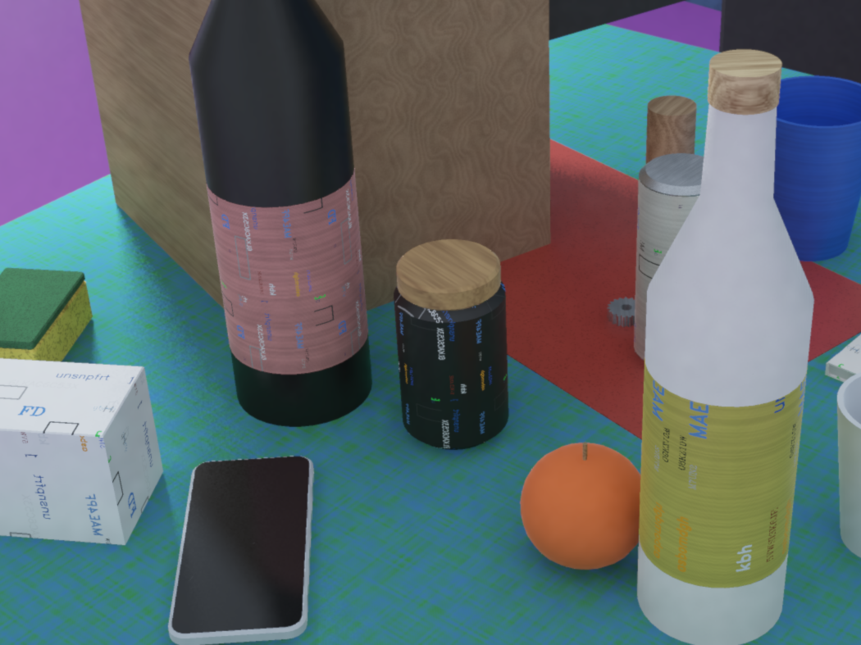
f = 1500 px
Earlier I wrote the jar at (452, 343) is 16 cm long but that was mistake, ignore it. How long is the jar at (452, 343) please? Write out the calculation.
Depth: about 89.4 cm
Opposite edges: (448, 239), (454, 449)
Size in pixels = sqrt((454 - 448)^2 + (449 - 239)^2) = 210 px
Physical size = depth * size in pixels / focal length = 89.4 * 210 / 1500 = 12.5 cm
